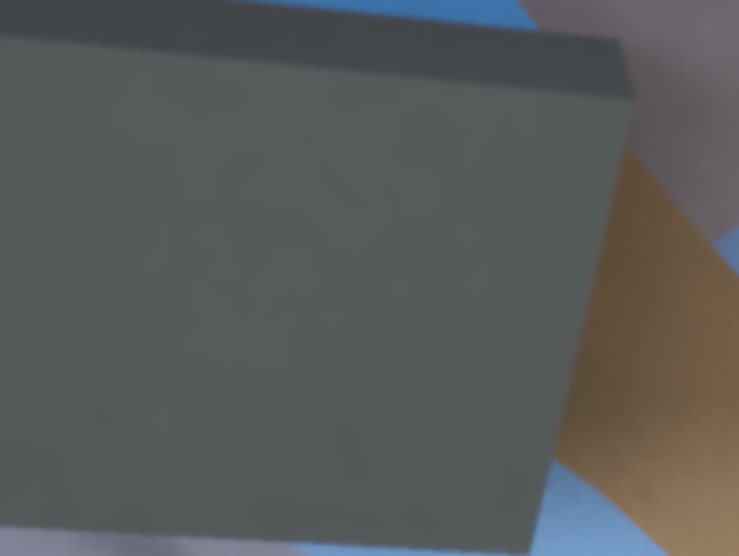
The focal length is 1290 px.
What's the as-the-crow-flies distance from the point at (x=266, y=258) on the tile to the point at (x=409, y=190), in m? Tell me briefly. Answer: My estimate is 0.013 m.
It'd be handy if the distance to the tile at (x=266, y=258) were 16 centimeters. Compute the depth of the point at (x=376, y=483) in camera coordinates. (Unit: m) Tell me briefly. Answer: About 0.117 m.
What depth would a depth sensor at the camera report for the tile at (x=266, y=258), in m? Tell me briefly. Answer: About 0.102 m from the camera.
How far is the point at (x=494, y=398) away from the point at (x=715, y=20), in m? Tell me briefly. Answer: They're about 0.036 m apart.
